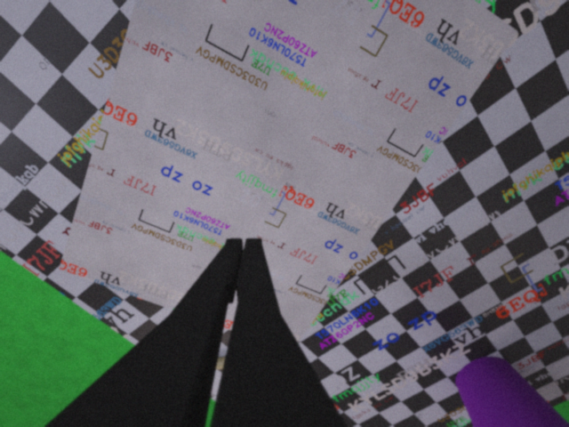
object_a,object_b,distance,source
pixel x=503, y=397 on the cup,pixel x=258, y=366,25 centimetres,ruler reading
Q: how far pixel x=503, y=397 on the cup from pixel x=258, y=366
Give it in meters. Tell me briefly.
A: Using the given value, 0.25 m.
